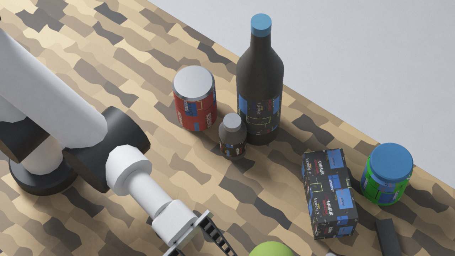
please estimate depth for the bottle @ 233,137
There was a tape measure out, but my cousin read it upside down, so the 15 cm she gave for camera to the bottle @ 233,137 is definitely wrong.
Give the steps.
Actual span ~ 4.6 cm
Edge pixels: (219, 137), (246, 136)
Span in the image = sqrt((246 - 219)**2 + (137 - 136)**2) = 27 px
Focal length ~ 660 px
Depth = focal length * actual span / span in the image = 660 * 4.6 / 27 = 112.4 cm
